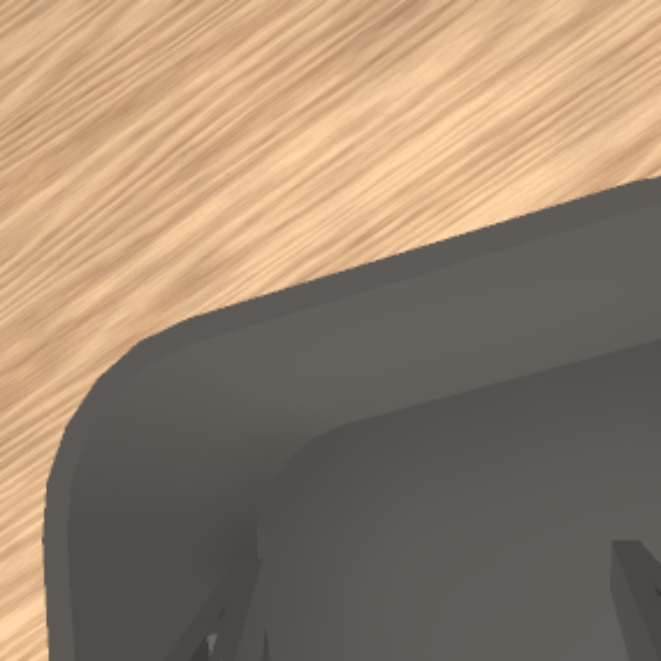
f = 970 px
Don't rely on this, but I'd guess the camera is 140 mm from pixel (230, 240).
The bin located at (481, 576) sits 216 mm from the camera.
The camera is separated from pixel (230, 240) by 271 mm.
